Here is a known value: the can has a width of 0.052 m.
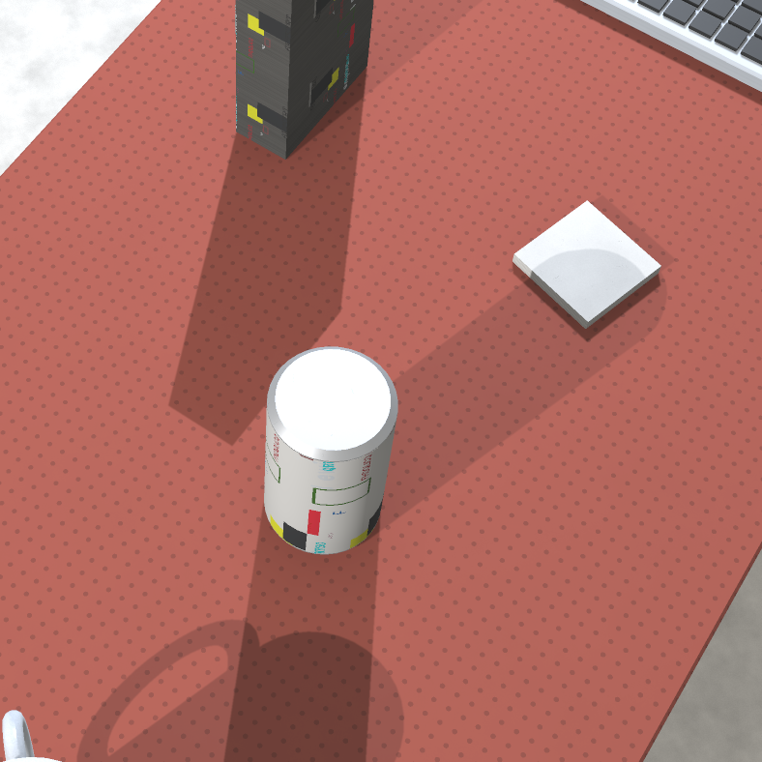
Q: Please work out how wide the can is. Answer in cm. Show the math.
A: Physical size = 5.2 cm (your figure)
No estimate is needed, so the answer is 5.2 cm.
